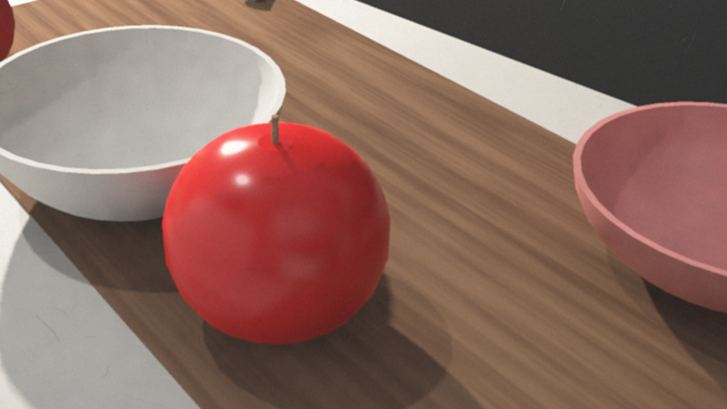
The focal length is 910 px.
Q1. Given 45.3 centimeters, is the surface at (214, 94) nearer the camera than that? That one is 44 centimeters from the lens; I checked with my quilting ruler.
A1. Yes

